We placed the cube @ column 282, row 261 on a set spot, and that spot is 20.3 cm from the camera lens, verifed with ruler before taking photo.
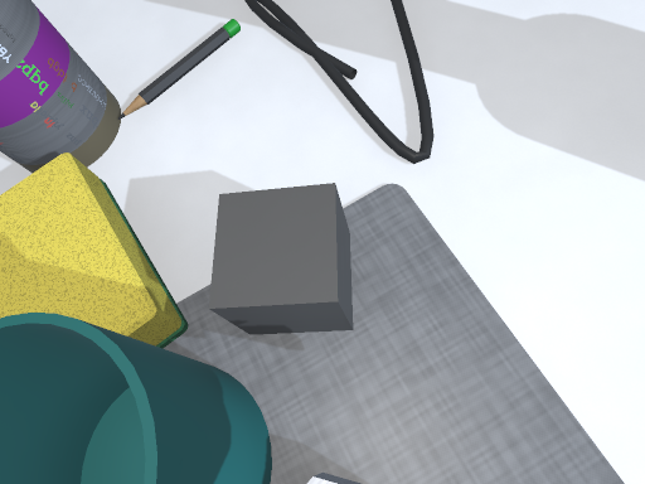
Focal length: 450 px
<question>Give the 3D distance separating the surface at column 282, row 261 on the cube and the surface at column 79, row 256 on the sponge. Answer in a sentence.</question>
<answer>I get 12.1 cm.</answer>
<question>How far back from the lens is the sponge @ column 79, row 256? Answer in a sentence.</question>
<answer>It's 24.5 cm away.</answer>
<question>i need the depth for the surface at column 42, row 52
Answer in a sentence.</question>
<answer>The camera is 26.3 cm from the surface at column 42, row 52.</answer>
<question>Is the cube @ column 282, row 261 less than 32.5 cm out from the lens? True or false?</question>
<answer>True.</answer>
